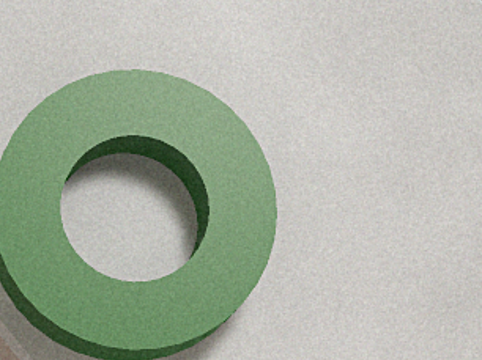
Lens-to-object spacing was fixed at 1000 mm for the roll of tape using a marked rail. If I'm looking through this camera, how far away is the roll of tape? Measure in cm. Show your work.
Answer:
Depth ≈ 100.0 cm (given)
So the depth is 100.0 cm.
